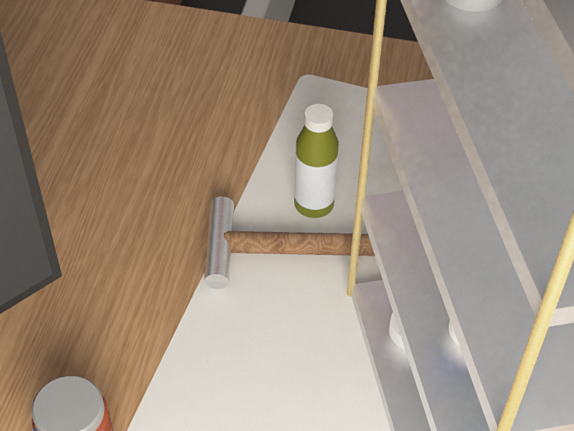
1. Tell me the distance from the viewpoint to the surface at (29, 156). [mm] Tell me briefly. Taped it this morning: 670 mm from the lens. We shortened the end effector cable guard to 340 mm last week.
The depth of the surface at (29, 156) is 670 mm.
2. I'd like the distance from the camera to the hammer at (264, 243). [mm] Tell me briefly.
The z-distance from the camera to the hammer at (264, 243) is 925 mm.
